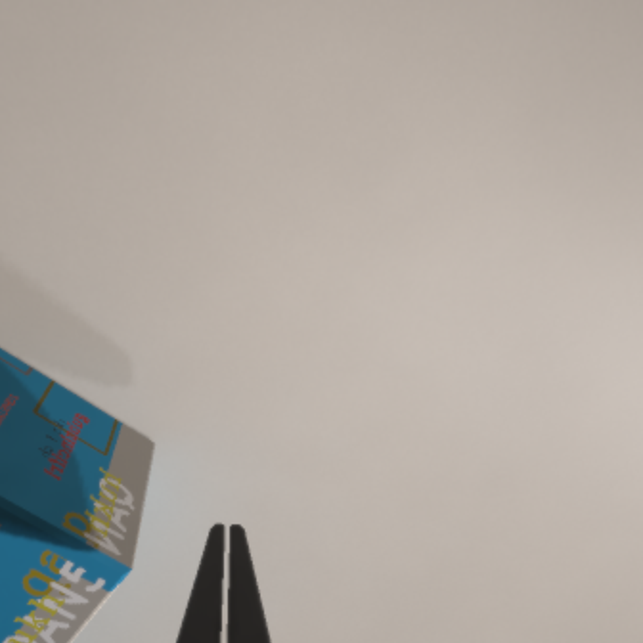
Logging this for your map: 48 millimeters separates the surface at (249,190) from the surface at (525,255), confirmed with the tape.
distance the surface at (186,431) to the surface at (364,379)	34 millimeters
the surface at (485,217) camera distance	106 millimeters
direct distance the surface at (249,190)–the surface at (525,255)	48 millimeters
